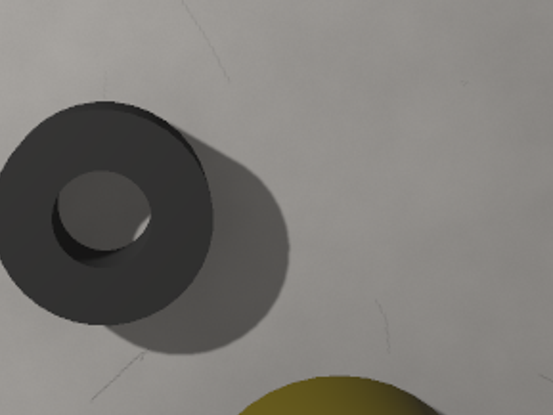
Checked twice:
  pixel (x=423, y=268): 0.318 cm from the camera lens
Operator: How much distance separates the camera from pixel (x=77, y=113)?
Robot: Around 0.27 m
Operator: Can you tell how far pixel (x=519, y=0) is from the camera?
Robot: Around 0.3 m
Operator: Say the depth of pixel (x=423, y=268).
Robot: That 0.318 cm doesn't fit this picture. I'd estimate 0.318 m.
